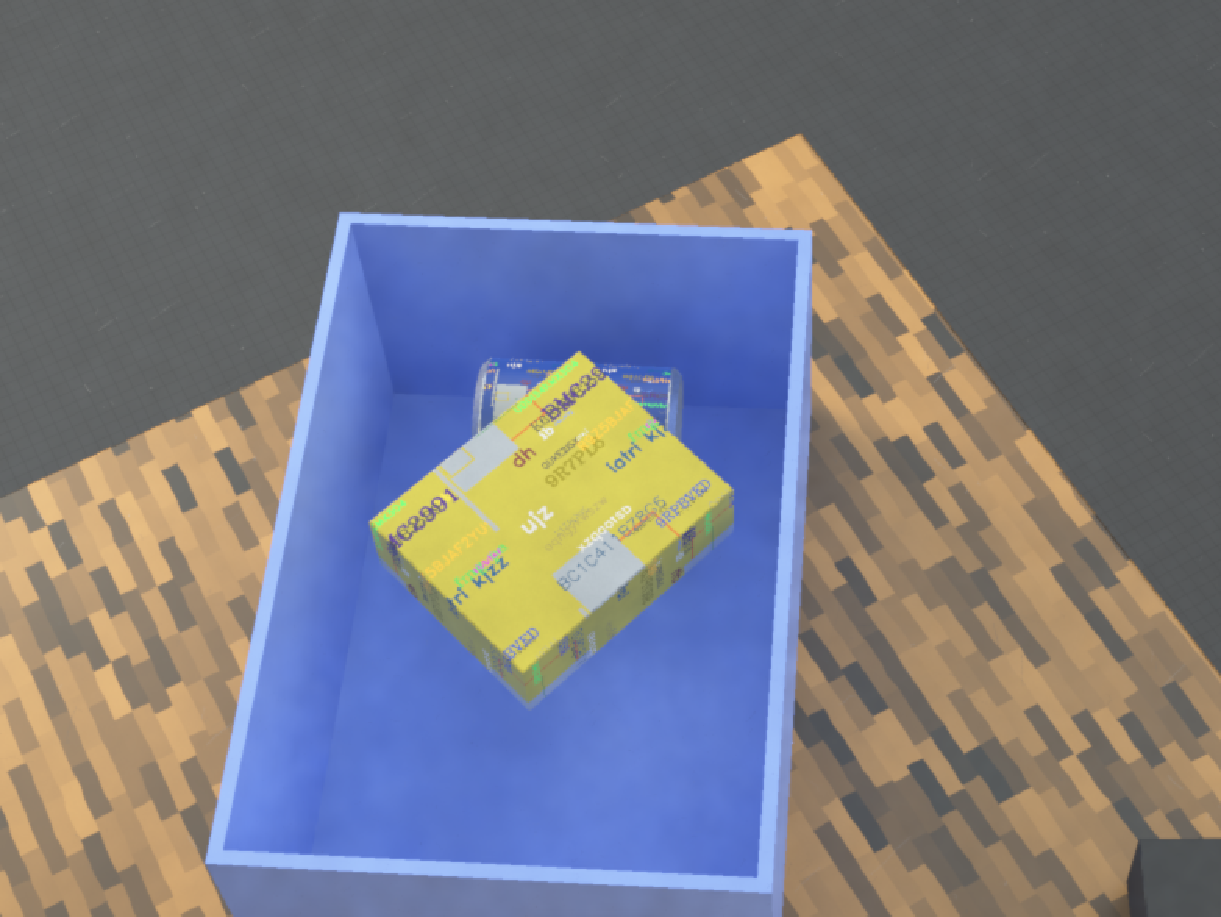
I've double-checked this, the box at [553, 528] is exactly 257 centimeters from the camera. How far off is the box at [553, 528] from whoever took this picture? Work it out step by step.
Depth = 257.0 cm (as stated)
Answer: 257.0 cm
